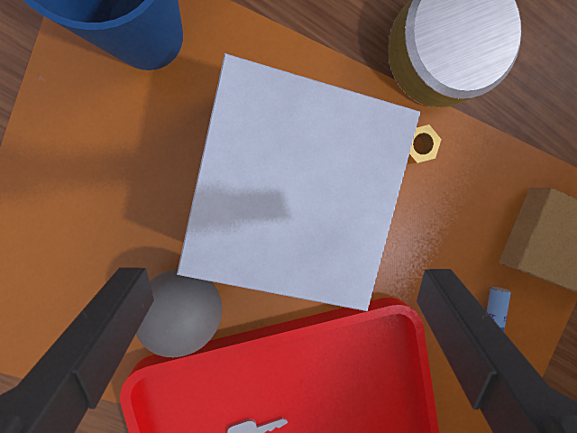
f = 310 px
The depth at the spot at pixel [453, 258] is 261 mm.
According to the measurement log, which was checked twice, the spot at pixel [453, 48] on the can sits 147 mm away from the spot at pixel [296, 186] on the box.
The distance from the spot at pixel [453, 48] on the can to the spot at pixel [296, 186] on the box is 147 mm.
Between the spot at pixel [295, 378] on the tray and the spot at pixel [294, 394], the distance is 14 mm.
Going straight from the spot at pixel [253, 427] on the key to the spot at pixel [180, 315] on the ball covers 133 mm.
